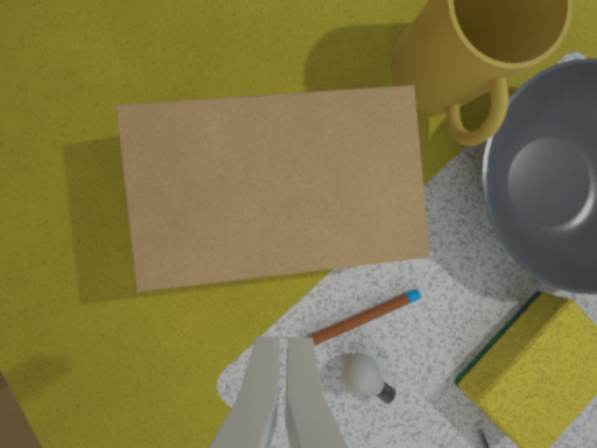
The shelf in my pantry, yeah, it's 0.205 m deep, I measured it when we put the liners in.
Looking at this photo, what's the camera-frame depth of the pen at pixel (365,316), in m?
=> 0.295 m.
